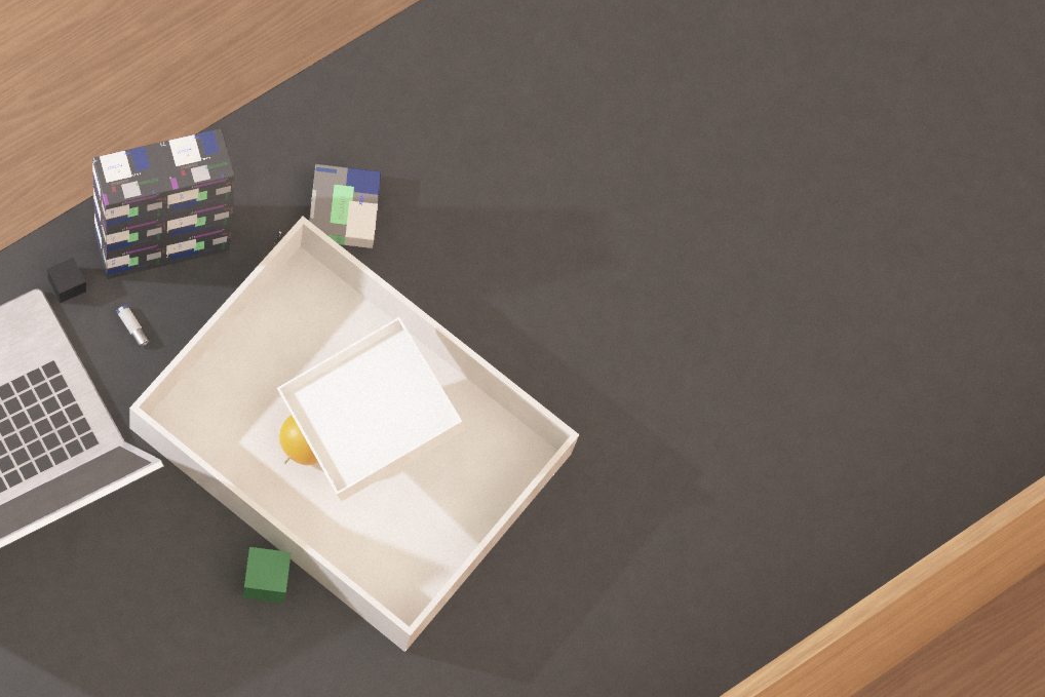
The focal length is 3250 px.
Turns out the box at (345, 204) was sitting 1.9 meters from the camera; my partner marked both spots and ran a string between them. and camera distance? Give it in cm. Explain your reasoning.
Depth ≈ 190.0 cm (given)
No estimate is needed, so the answer is 190.0 cm.
